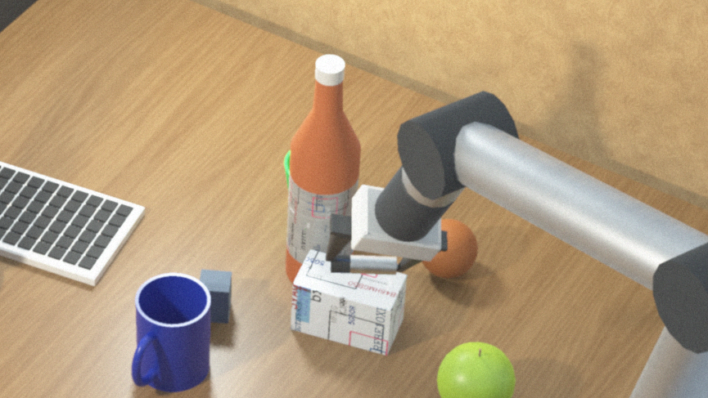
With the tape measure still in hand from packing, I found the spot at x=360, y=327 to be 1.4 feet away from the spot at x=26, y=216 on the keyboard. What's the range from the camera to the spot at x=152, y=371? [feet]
8 feet.
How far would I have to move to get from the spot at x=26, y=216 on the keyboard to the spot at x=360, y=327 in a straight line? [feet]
1.4 feet.
